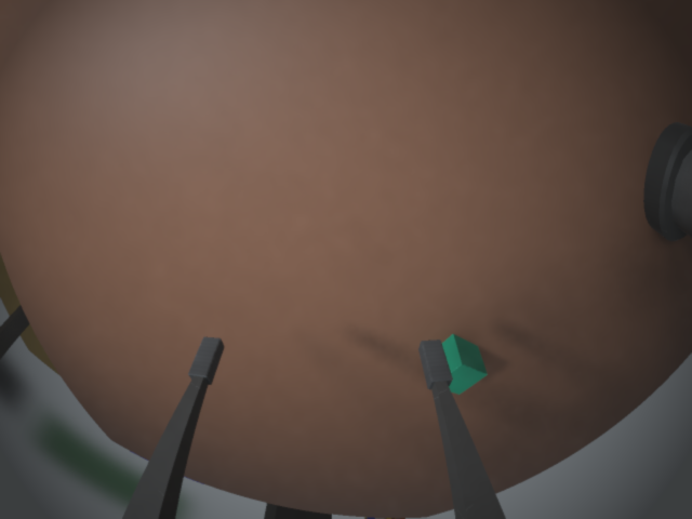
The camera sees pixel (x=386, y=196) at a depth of 142 mm.
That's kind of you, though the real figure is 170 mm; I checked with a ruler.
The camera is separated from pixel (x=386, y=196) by 170 mm.
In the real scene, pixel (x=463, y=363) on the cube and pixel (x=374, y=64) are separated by 212 mm, point to point.
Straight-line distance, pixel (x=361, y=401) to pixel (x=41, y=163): 427 mm.
